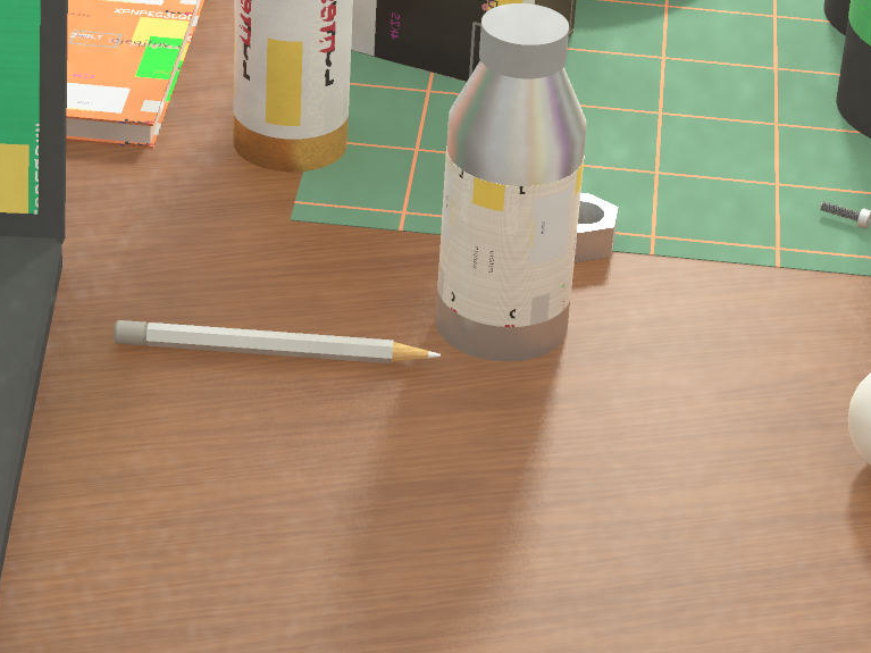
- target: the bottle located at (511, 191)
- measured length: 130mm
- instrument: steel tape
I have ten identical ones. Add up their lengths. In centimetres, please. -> 130cm.
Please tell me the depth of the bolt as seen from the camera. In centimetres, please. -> 108.8cm.
